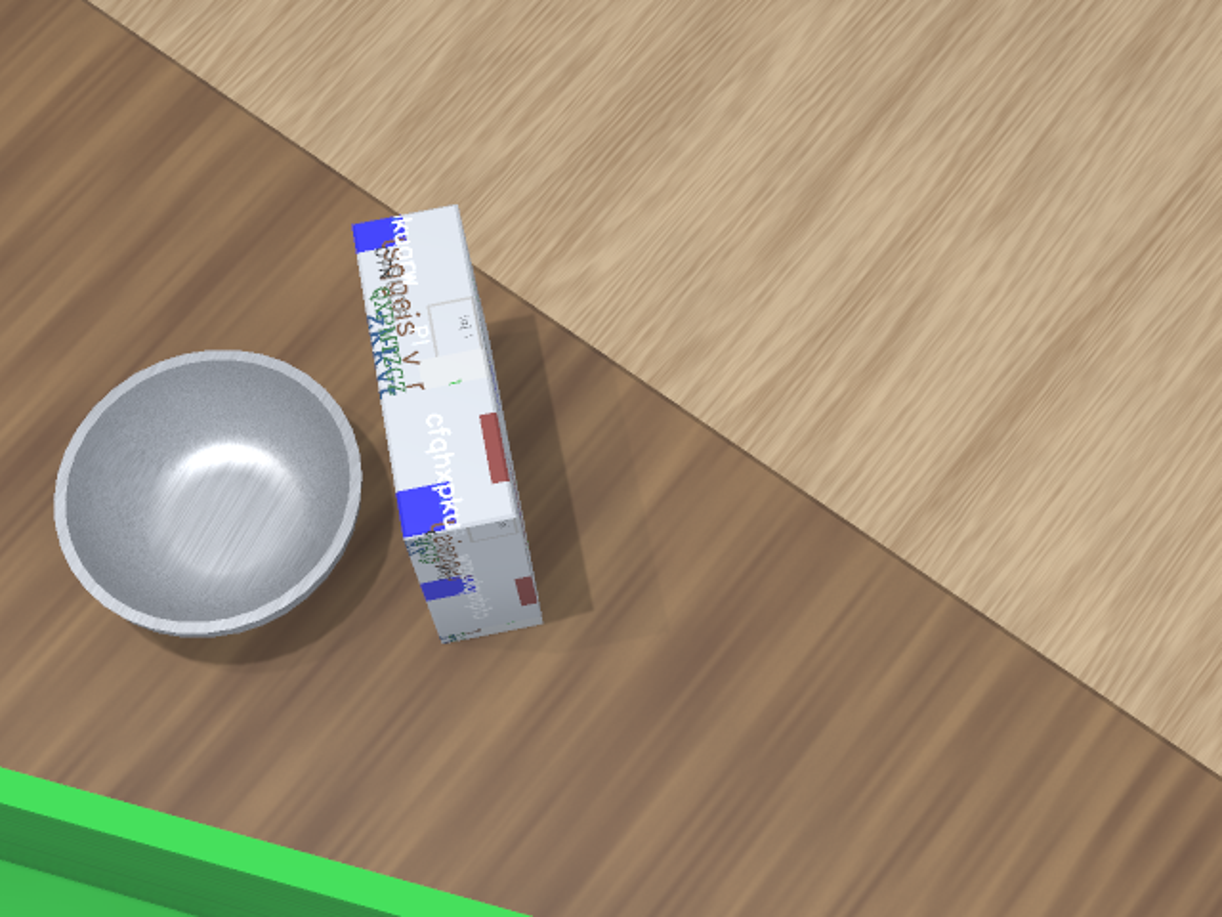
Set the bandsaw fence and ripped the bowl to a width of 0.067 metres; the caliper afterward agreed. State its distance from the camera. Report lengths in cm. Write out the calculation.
Actual size ≈ 6.7 cm (your figure)
Edge pixels: (56, 493), (359, 493)
Size in the image = 359 - 56 = 303 px
Focal length ≈ 2320 px
Distance = focal length * actual size / size in the image = 2320 * 6.7 / 303 = 51.3 cm
